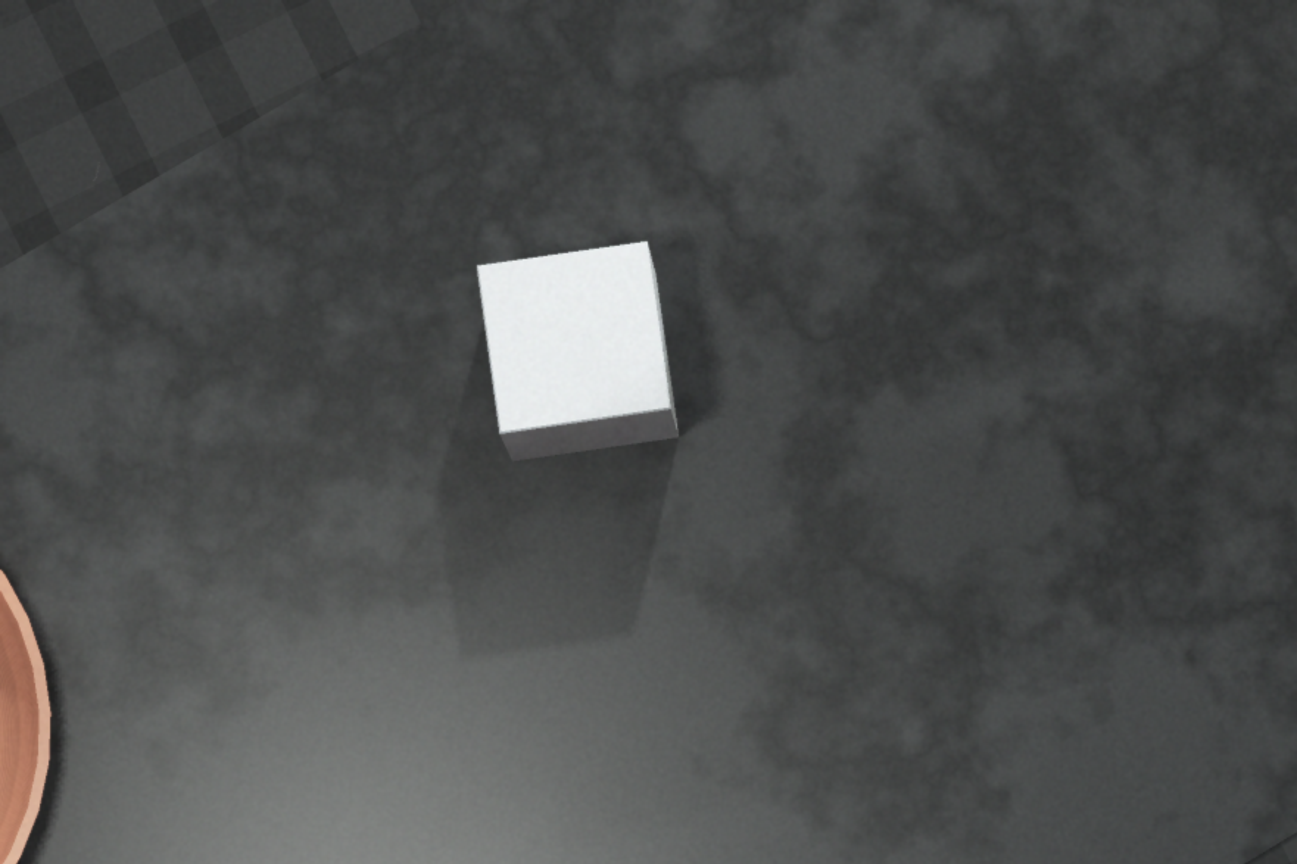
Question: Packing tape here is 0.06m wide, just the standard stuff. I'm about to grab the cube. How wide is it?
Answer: 0.05m

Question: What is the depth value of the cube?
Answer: 1.5m

